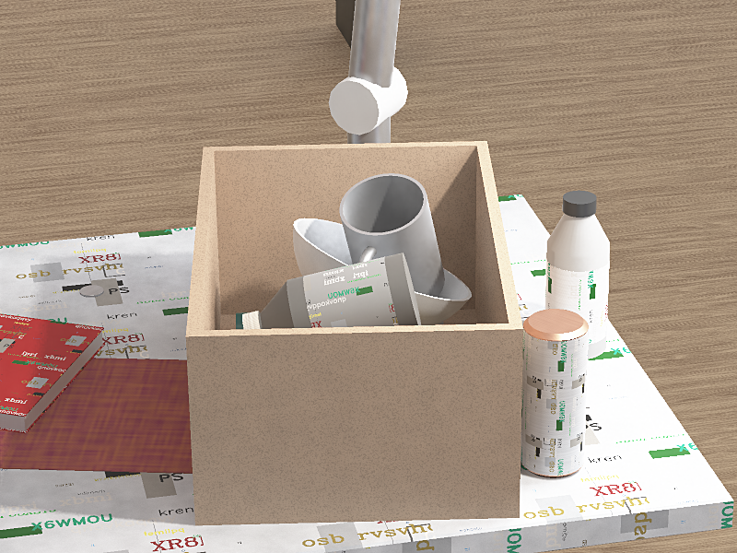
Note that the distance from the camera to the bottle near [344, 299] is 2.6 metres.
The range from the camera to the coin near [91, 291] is 3.1 metres.
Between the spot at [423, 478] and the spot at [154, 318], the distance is 0.6 metres.
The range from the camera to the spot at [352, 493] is 2.6 metres.
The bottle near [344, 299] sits 2.6 metres from the camera.
